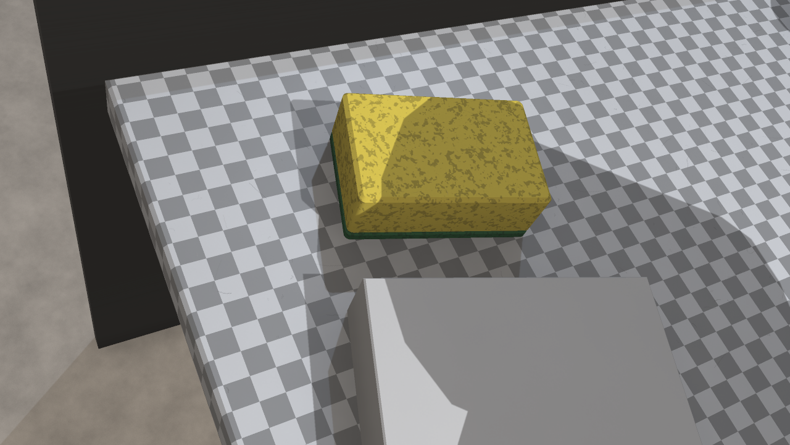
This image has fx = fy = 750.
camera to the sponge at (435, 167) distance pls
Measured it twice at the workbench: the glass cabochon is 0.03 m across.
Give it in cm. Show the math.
True size ~ 7.3 cm
Edge pixels: (439, 97), (441, 237)
Size in pixels = sqrt((441 - 439)**2 + (237 - 97)**2) = 140 px
Depth = focal length * true size / size in pixels = 750 * 7.3 / 140 = 39.1 cm
